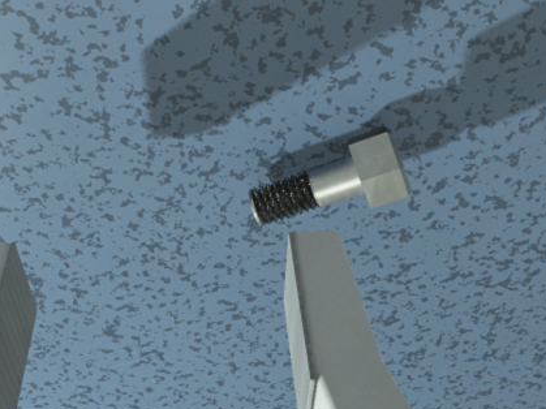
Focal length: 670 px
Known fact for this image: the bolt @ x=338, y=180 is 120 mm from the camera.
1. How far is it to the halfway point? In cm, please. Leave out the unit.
6
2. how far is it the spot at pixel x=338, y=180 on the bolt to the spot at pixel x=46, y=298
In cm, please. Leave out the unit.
7.3
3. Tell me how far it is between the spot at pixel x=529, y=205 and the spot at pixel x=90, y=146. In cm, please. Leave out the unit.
8.9
